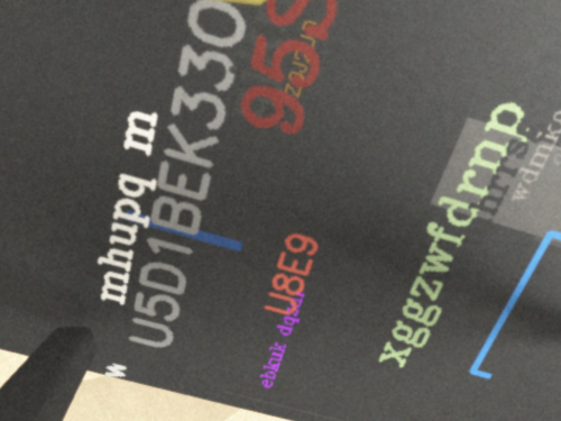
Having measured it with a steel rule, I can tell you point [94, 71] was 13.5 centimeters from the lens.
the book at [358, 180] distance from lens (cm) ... 14
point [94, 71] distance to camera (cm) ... 13.5
